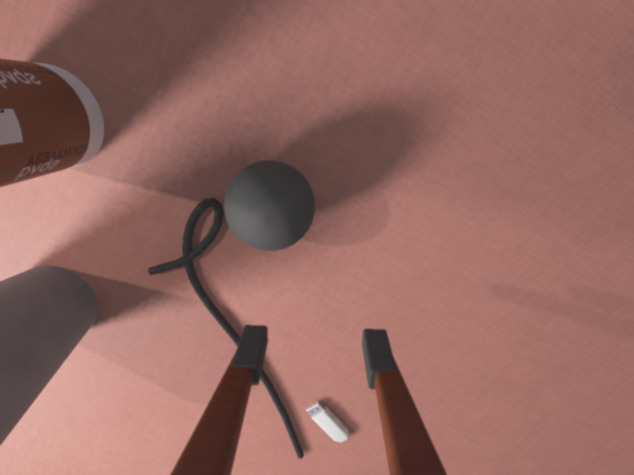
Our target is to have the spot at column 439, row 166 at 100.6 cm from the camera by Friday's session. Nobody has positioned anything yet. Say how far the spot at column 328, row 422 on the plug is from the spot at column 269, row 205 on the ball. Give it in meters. 0.225 metres.
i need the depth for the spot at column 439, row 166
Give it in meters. 0.238 metres.
